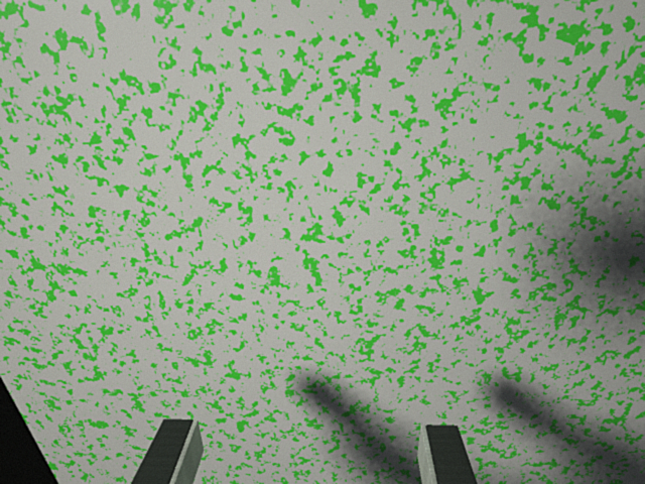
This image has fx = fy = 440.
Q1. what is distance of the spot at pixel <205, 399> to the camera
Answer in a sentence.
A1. The camera is 8 inches from the spot at pixel <205, 399>.

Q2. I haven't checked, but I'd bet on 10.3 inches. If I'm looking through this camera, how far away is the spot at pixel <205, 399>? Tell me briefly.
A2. 8 inches, roughly.

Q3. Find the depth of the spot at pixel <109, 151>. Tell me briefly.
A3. Somewhere near 6 inches.

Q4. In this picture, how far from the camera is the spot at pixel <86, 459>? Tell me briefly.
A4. Roughly 8.7 inches.

